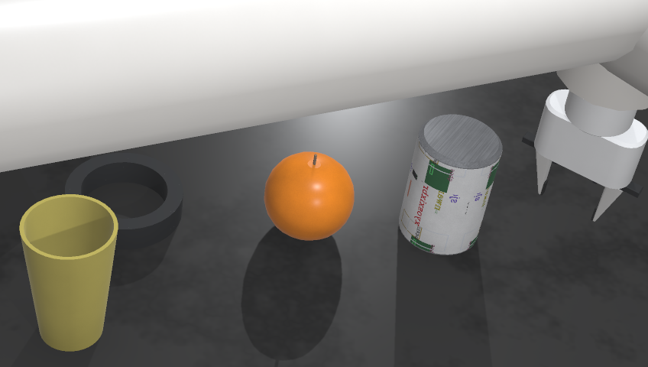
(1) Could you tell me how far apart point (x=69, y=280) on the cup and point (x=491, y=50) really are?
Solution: Approx. 0.385 m
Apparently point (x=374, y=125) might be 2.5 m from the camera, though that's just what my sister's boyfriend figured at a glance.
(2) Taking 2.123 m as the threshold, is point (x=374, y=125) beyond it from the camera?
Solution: Nope
